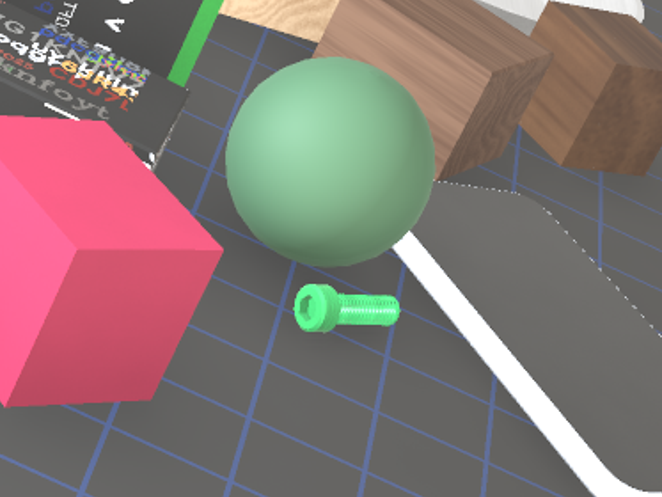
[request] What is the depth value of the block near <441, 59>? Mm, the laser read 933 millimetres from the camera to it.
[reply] Depth: 933 millimetres.
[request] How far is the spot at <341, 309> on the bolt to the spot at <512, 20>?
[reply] I get 328 millimetres.
